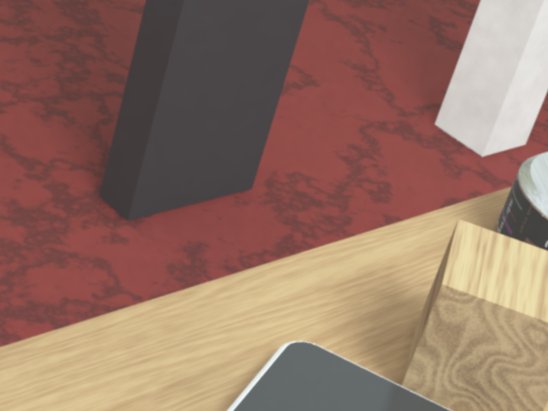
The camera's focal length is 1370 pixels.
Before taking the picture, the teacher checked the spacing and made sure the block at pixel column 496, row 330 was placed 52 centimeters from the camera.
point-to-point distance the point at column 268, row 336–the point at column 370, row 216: 173 centimeters
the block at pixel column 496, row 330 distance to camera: 52 centimeters
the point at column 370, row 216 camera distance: 228 centimeters
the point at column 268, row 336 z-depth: 55 centimeters
